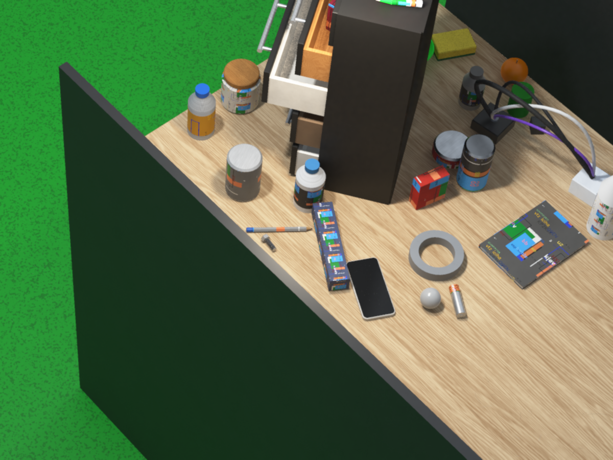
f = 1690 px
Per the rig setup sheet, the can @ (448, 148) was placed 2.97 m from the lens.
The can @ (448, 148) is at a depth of 2.97 m.
